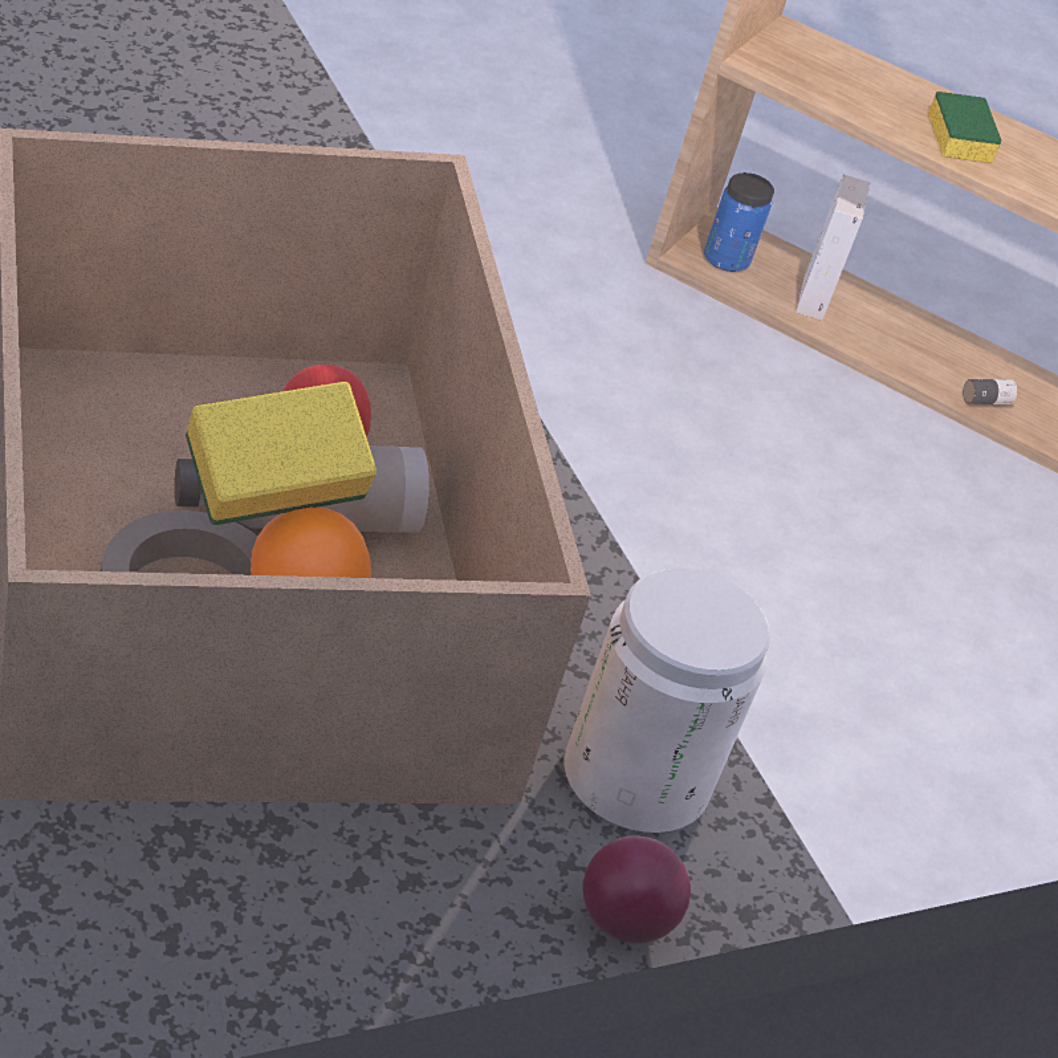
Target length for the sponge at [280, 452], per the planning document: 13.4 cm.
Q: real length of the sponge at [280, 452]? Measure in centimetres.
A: 10 cm
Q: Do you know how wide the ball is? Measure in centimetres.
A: 5.6 cm
